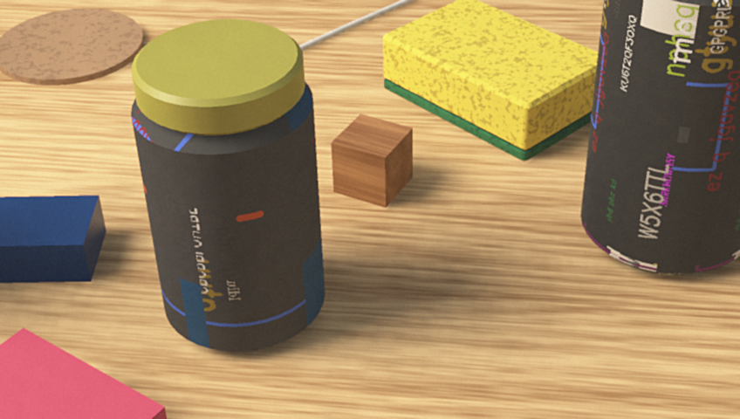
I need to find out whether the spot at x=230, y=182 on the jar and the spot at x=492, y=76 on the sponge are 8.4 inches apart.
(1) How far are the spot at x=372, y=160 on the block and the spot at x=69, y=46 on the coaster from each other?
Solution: 9.3 inches.
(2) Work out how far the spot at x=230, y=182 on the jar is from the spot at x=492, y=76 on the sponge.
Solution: 8.2 inches.
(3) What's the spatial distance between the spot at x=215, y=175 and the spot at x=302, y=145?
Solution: 1.4 inches.
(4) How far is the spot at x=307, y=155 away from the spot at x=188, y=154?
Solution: 1.9 inches.
